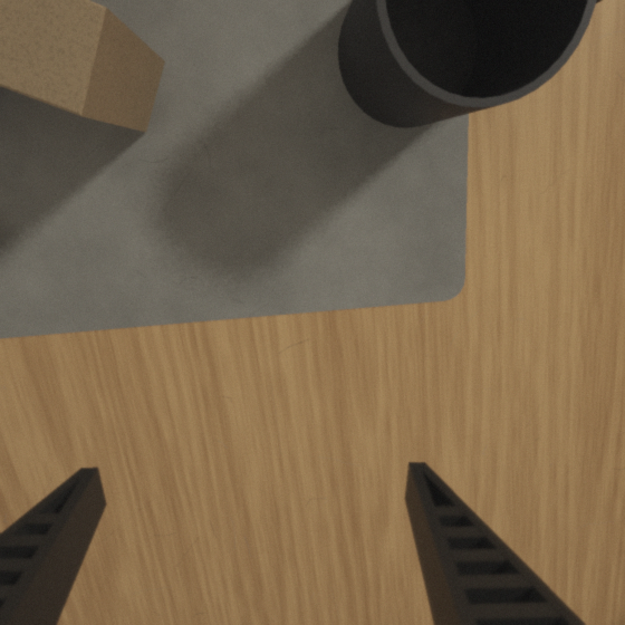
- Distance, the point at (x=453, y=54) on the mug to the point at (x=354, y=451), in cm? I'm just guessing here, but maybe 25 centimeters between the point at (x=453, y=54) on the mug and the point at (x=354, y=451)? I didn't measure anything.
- About 24 centimeters apart.
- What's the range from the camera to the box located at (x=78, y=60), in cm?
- Close to 17 centimeters.
